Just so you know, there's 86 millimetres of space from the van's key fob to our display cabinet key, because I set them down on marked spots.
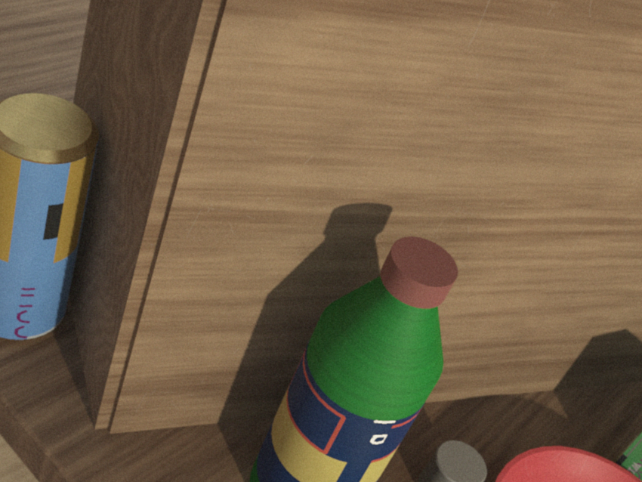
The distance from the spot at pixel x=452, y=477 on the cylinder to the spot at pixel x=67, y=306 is 239 millimetres.
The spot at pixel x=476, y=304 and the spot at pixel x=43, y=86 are 375 millimetres apart.
